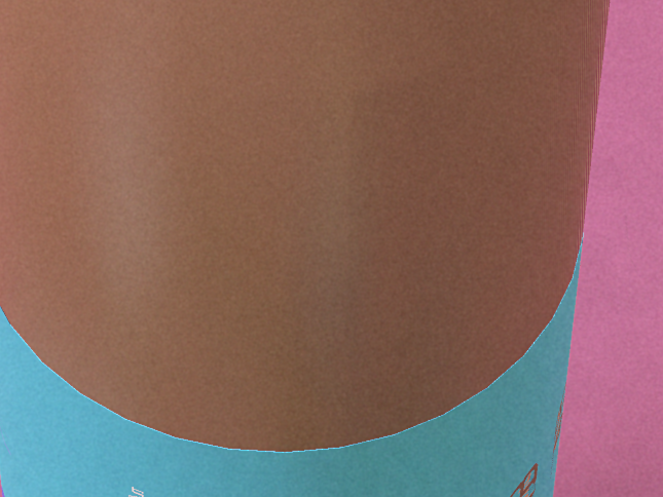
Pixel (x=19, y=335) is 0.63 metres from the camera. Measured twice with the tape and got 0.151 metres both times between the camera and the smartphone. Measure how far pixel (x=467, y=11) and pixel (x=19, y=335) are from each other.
0.123 metres
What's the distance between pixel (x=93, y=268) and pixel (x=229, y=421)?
Straight line: 0.038 metres.
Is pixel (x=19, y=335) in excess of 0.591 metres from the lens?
yes
